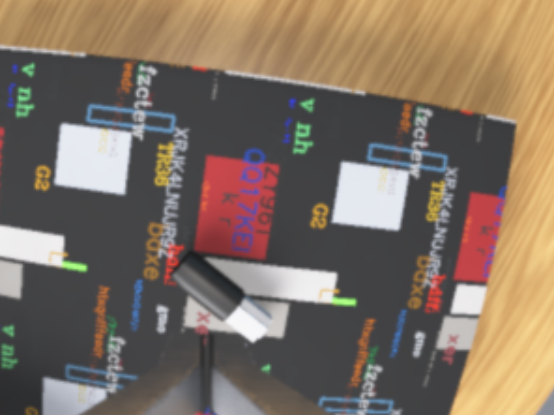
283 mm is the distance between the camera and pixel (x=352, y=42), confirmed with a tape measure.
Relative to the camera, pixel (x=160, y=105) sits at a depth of 242 mm.
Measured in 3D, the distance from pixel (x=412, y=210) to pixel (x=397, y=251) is 22 mm.
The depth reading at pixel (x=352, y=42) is 283 mm.
